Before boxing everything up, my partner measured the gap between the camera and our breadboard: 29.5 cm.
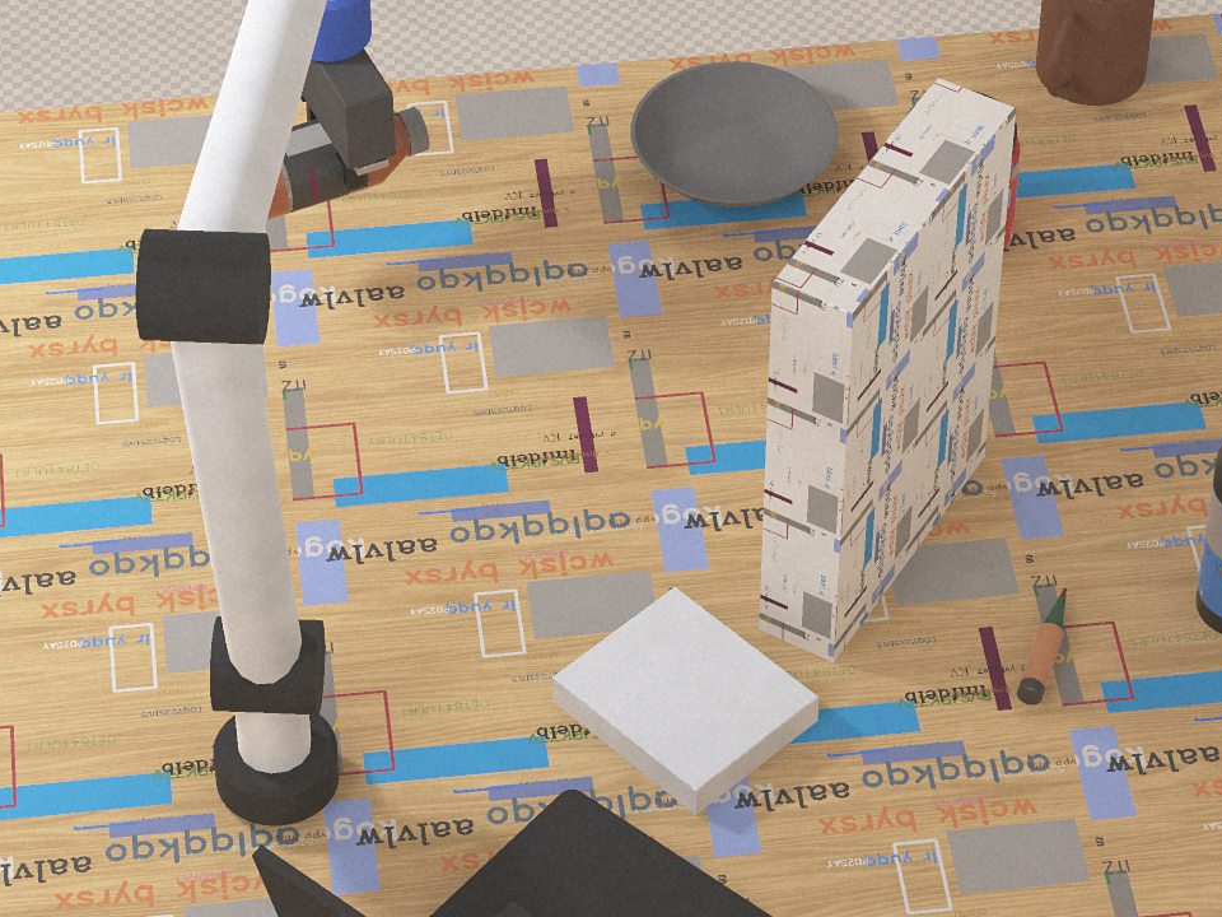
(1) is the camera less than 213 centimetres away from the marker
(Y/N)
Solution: N
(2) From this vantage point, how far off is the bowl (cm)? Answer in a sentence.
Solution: The bowl sits about 308 centimetres away.
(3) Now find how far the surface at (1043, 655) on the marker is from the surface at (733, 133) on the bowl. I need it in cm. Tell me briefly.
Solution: Close to 52 centimetres.
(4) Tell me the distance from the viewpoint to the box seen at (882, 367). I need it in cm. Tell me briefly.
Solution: Close to 262 centimetres.
